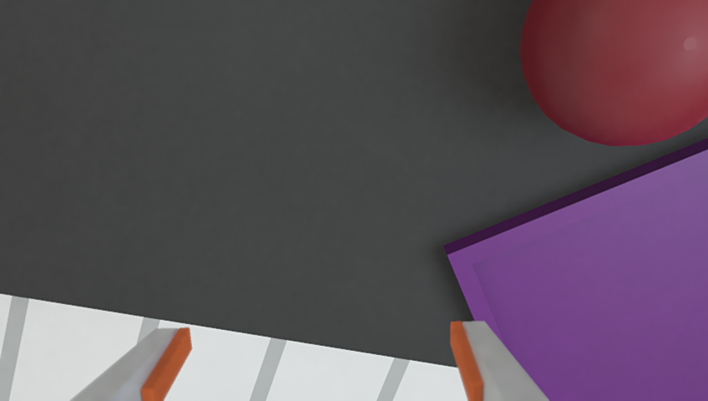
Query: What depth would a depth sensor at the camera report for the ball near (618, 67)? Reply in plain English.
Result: It's about 0.153 metres away.
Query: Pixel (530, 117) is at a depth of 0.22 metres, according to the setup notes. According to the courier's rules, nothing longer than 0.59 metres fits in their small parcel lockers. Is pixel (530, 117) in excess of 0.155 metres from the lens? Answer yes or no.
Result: yes
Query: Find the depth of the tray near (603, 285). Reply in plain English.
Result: It's 0.238 metres away.
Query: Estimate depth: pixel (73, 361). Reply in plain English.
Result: Depth: 0.251 metres.
